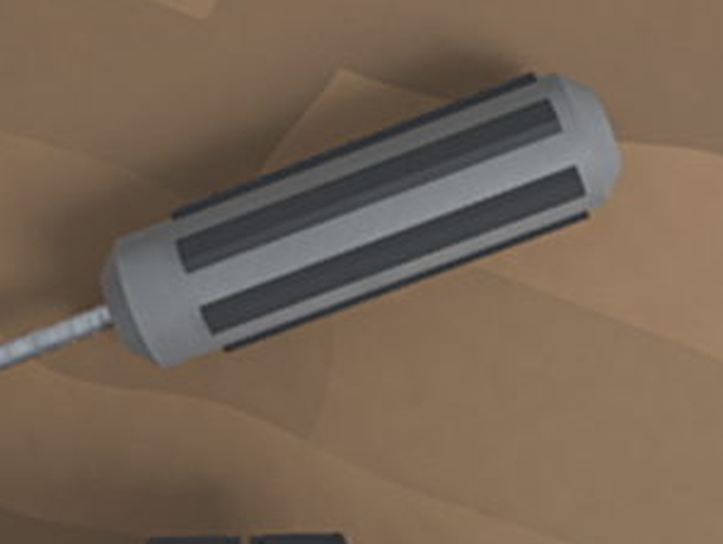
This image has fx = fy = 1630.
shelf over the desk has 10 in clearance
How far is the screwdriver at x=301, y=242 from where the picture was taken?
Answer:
Roughly 6.8 in.
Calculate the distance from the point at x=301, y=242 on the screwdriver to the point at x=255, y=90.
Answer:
Roughly 1 in.
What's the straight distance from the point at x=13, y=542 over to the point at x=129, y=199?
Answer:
Roughly 1.7 in.
